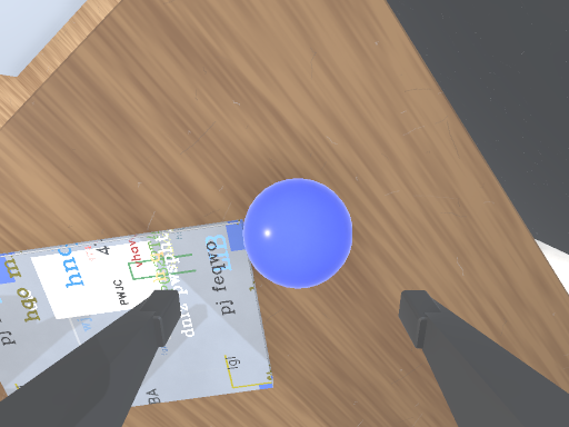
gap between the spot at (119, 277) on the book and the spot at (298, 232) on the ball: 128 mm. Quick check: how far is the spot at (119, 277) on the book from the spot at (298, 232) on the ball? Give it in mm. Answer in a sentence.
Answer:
It's 128 mm, as stated.
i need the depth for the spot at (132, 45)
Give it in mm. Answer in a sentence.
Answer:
That's 166 mm.
